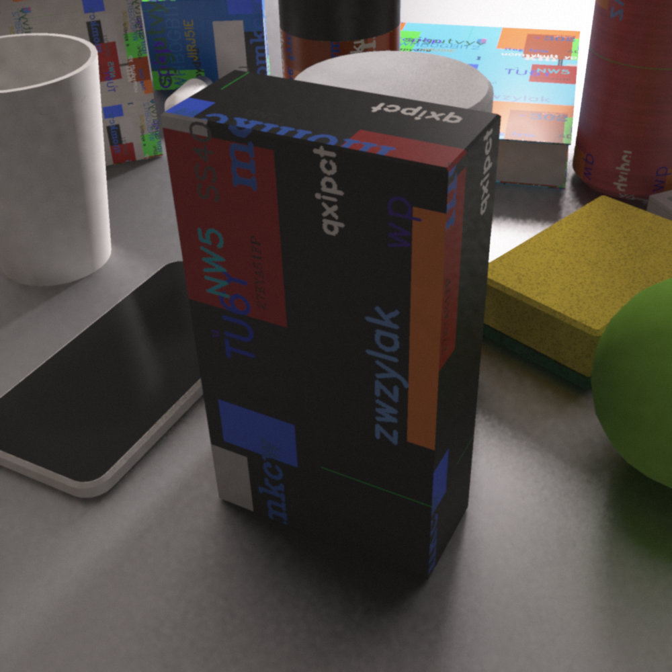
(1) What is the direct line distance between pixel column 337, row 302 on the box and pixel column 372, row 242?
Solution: 0.025 meters
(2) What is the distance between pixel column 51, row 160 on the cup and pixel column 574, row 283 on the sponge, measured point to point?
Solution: 0.251 meters
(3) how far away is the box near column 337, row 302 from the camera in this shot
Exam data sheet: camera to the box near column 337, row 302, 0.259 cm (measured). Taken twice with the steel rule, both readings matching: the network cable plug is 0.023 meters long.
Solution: Roughly 0.259 meters. The 0.259 cm figure must have the wrong number or unit.
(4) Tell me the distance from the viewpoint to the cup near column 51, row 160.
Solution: 0.426 meters
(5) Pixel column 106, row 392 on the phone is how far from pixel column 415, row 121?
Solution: 0.205 meters
